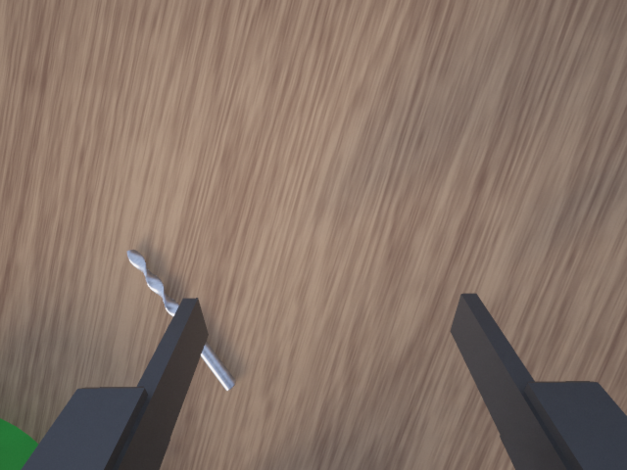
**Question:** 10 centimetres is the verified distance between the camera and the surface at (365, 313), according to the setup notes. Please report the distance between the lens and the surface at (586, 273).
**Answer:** about 9 centimetres

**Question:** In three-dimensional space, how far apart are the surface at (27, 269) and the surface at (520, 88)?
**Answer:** about 18 centimetres

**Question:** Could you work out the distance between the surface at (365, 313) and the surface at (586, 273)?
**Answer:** about 6 centimetres

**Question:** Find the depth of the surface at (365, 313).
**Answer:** 10 centimetres

